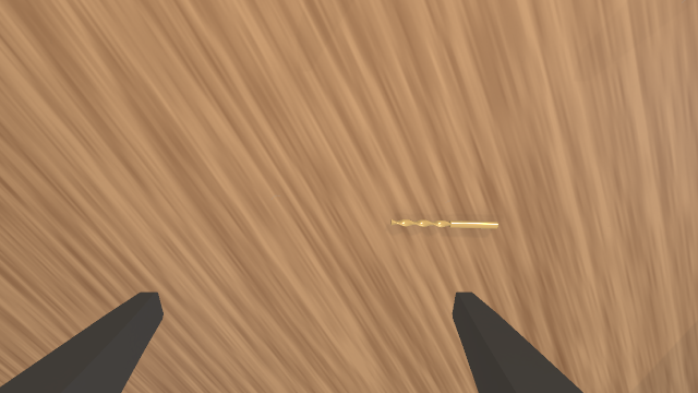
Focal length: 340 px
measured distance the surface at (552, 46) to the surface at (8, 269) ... 26.4 cm
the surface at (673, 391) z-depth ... 20.4 cm
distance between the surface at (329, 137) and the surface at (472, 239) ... 8.3 cm
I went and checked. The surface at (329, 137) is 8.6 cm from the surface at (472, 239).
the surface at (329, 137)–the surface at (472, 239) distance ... 8.6 cm
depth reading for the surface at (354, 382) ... 20.7 cm
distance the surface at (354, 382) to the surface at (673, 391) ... 19.7 cm
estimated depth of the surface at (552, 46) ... 13.4 cm
